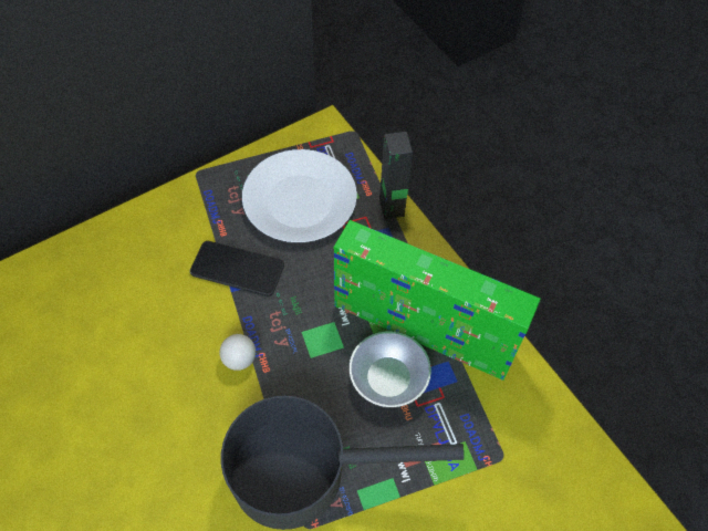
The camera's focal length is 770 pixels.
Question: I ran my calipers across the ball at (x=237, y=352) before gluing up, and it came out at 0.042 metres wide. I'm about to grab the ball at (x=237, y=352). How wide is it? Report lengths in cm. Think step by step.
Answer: Actual size ≈ 4.2 cm (your figure)
No estimate is needed, so the answer is 4.2 cm.
